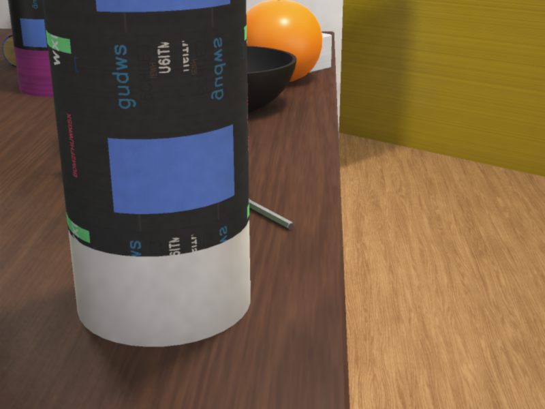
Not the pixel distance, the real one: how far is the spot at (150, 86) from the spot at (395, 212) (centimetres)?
approx. 255.9 cm

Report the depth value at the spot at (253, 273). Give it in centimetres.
approx. 37.3 cm

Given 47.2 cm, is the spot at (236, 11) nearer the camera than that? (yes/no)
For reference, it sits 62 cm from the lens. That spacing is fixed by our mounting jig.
no

